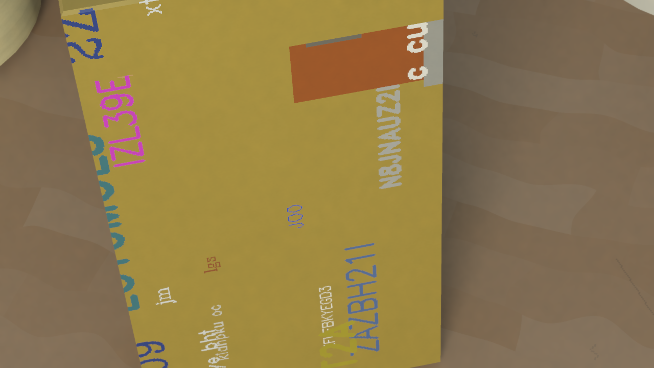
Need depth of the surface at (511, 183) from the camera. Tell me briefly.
It's 0.605m away.
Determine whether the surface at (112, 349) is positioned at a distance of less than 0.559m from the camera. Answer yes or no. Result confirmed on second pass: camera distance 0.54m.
yes
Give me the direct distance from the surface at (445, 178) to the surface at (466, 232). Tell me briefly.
0.022m
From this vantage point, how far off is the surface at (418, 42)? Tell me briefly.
The camera is 0.423m from the surface at (418, 42).
